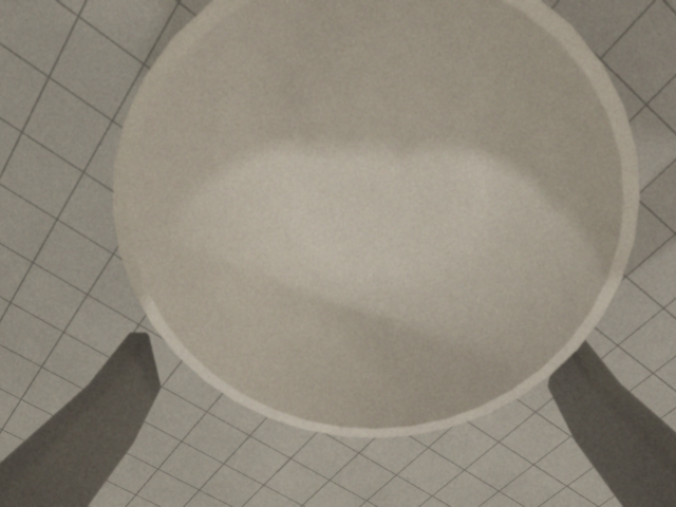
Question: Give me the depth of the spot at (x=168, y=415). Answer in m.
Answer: Roughly 0.172 m.

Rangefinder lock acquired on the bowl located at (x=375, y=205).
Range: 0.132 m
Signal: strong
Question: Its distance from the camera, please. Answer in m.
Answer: From what you told me, 0.132 m.

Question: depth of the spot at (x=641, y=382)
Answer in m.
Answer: 0.158 m.

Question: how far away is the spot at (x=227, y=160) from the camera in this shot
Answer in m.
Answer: The depth is 0.123 m.

